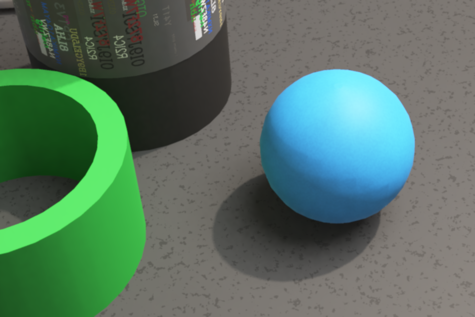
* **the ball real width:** 5.5cm
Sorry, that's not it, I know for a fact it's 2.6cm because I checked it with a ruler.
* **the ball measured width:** 2.6cm
